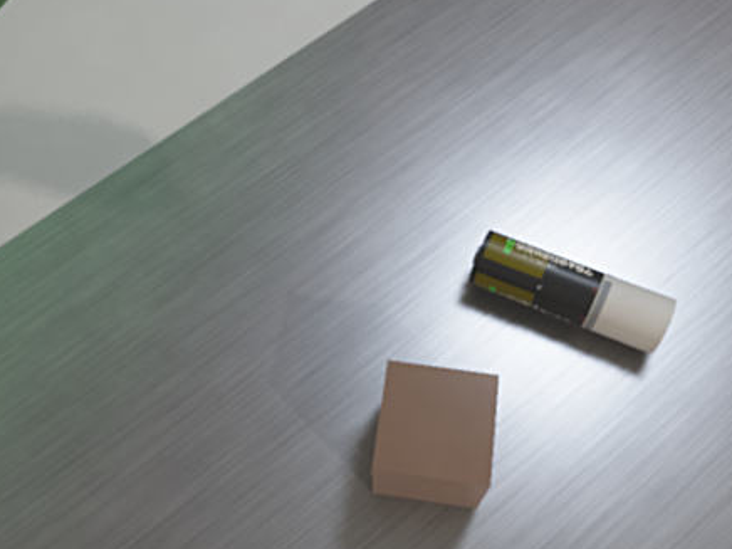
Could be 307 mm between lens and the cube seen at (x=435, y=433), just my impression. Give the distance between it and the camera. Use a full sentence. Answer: The camera sees the cube seen at (x=435, y=433) at a depth of 238 mm.
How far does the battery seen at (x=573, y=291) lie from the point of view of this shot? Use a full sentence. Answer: The range from the camera to the battery seen at (x=573, y=291) is 277 mm.
